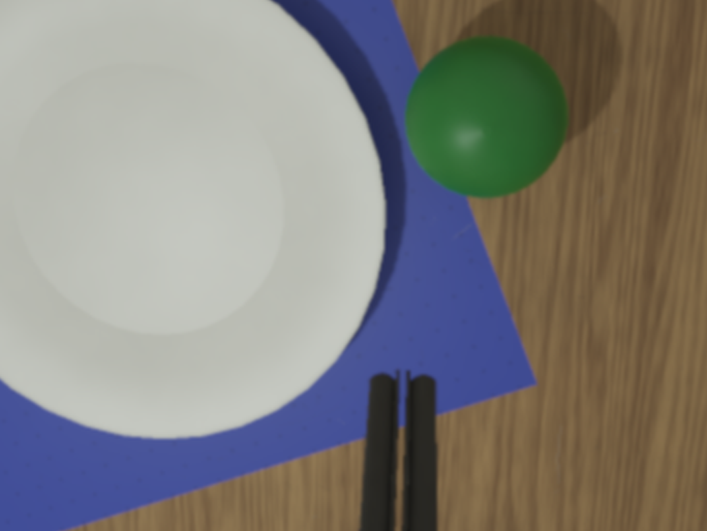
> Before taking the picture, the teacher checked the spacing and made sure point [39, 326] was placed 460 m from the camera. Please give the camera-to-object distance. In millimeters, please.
It looks closer to 462 mm, so I'd double-check that 460 m.
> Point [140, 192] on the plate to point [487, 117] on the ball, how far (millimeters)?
roughly 192 mm
